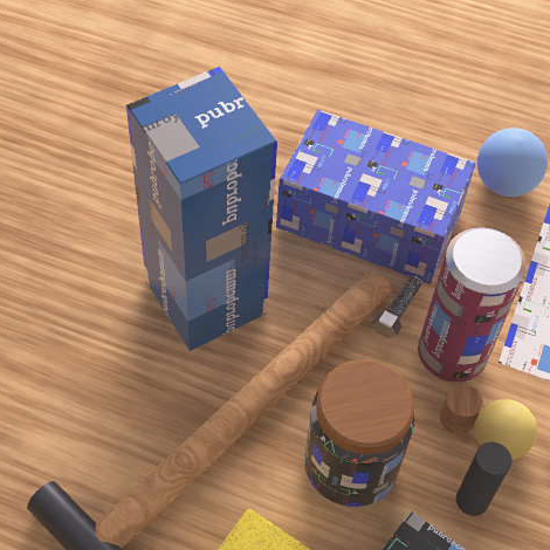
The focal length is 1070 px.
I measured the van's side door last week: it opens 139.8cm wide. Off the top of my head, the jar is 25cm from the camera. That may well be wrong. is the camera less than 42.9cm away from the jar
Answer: no
